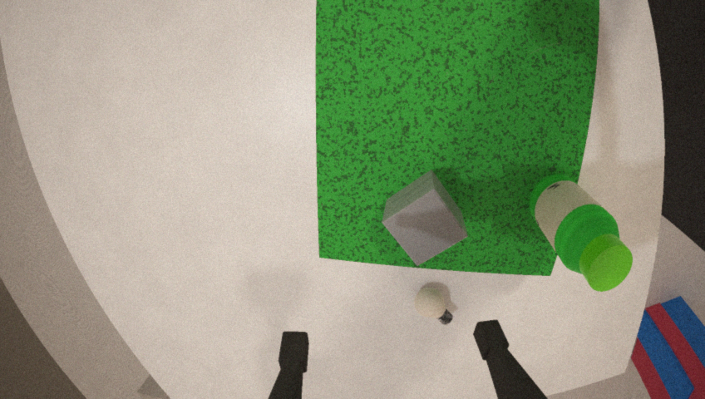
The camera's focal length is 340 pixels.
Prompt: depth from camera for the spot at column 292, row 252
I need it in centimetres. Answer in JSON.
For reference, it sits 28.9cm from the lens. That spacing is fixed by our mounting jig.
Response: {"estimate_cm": 28.9}

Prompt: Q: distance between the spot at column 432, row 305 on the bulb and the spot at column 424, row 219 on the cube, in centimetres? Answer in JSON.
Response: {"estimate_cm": 8.8}

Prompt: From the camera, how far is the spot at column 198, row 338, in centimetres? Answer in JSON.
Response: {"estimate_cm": 37}

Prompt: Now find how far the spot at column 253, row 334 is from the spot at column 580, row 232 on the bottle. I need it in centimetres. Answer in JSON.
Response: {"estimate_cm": 32.8}

